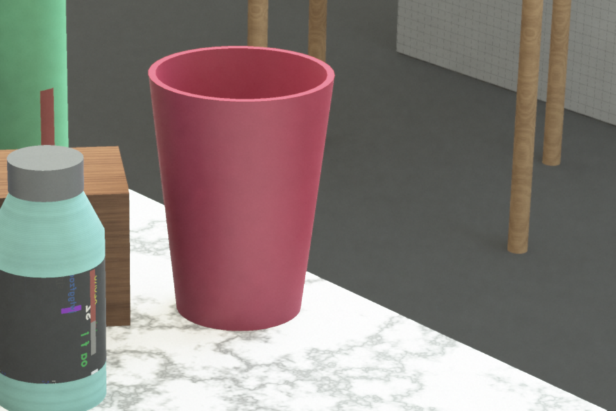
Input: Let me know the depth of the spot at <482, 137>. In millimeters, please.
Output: around 3425mm
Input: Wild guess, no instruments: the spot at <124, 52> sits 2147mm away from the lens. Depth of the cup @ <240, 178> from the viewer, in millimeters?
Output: around 898mm
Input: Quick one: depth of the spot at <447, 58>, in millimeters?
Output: around 3757mm
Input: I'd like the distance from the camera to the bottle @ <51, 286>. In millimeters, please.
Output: around 829mm
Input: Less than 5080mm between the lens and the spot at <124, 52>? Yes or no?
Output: yes
